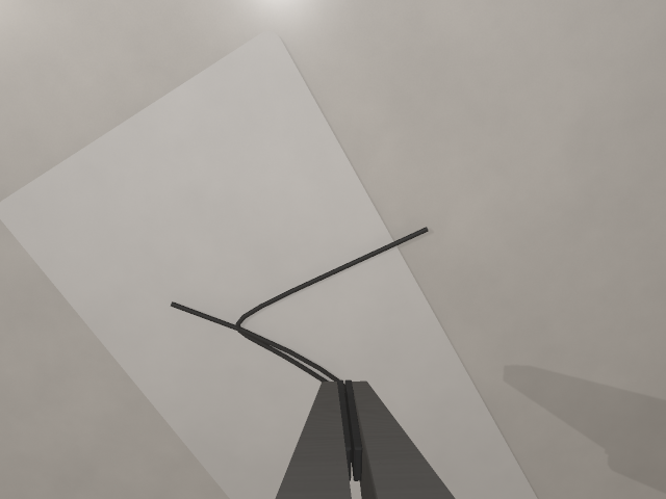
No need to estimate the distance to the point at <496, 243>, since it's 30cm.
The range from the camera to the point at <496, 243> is 30cm.
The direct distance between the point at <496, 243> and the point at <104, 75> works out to 30.8cm.
